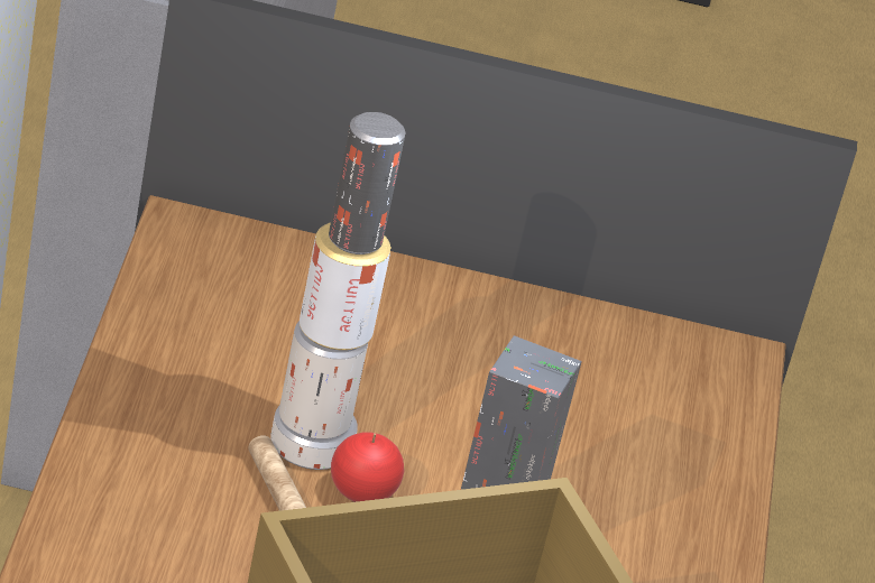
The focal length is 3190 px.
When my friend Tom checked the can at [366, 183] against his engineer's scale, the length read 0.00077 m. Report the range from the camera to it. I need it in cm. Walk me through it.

0.00077 m can't be right, so I'll go by the picture.
Real size ≈ 13.9 cm
Endpoints: (352, 252), (380, 114)
Size in the image = √((380 - 352)² + (252 - 114)²) = 141 px
Depth = focal length · real size / size in the image = 3190 · 13.9 / 141 = 314.5 cm
